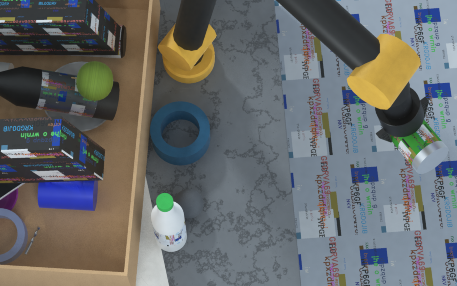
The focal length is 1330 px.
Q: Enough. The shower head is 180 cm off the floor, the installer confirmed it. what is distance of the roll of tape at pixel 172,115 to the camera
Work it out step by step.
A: Physical size ≈ 11.4 cm
Opposite edges: (150, 135), (209, 131)
Apparent size = √((209 - 150)² + (135 - 131)²) = 59 px
Distance from the camera = focal length · physical size / apparent size = 1330 · 11.4 / 59 = 257.0 cm
